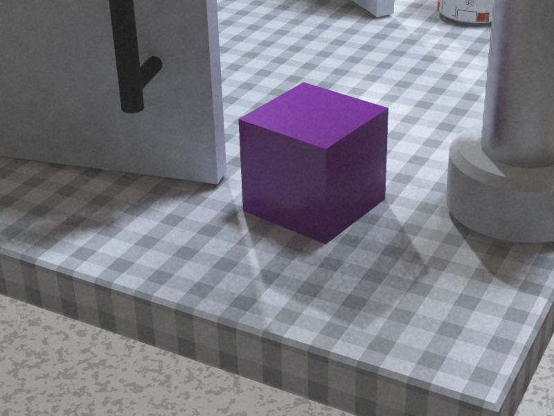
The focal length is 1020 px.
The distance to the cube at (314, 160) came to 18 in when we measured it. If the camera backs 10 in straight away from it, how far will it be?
It works out to 28 in.
